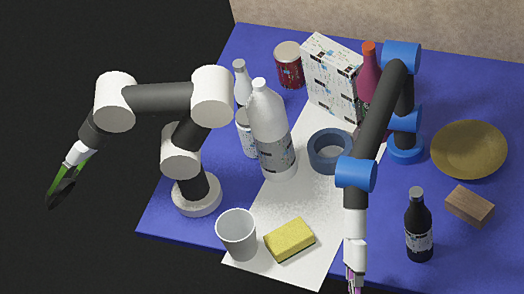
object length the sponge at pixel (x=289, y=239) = 0.1 m
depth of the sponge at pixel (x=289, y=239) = 2.31 m
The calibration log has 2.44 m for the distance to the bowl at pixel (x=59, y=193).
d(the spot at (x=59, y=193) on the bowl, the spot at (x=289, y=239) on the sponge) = 0.58 m
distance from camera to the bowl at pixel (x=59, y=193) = 2.44 m
